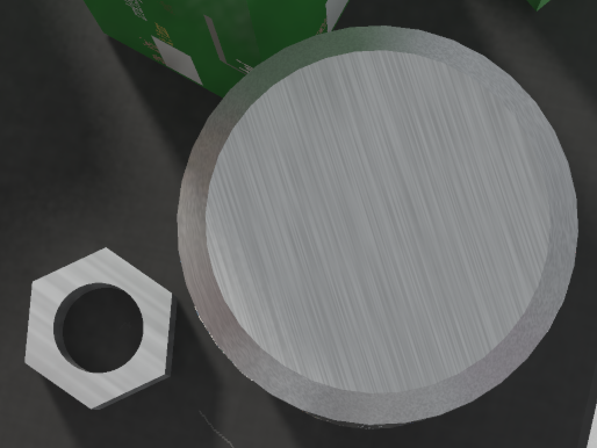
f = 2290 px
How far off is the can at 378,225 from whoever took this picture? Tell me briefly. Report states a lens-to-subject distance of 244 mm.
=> According to the information above, 244 mm.
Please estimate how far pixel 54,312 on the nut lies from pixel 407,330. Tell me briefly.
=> I get 111 mm.
